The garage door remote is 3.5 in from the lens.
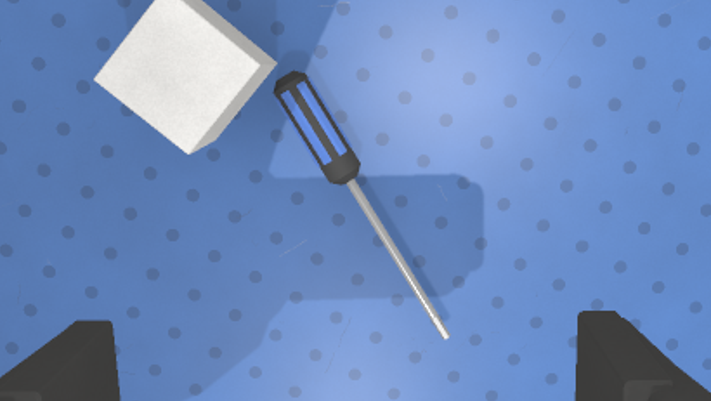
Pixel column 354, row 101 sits 9.9 in from the camera.
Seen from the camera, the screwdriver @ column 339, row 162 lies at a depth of 9.5 in.
